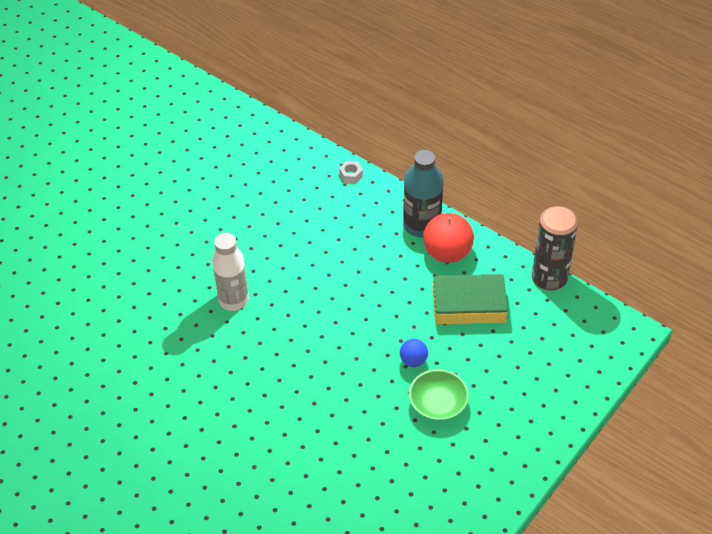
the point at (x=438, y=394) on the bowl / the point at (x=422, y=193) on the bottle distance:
0.3 meters
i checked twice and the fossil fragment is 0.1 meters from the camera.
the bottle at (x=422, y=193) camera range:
1.83 meters
